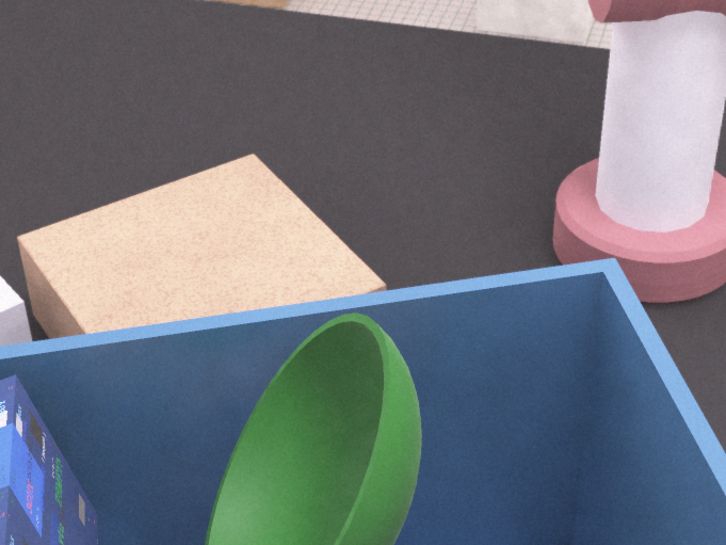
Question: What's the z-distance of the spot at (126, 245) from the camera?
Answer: Roughly 744mm

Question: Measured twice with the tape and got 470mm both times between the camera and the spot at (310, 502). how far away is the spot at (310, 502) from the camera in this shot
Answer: 470mm

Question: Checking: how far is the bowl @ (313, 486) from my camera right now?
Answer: Roughly 472mm

